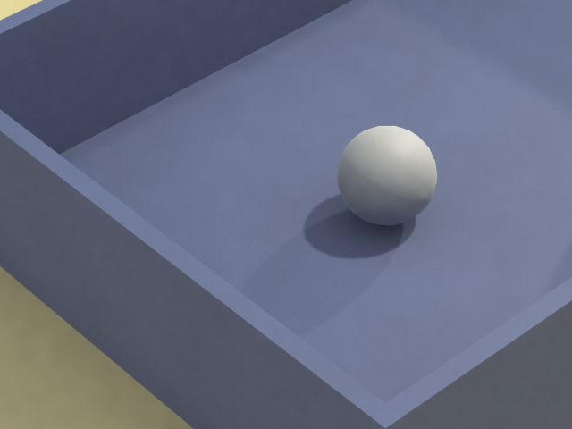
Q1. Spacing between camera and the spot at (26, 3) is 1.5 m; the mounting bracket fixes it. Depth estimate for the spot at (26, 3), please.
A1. 1.5 m.

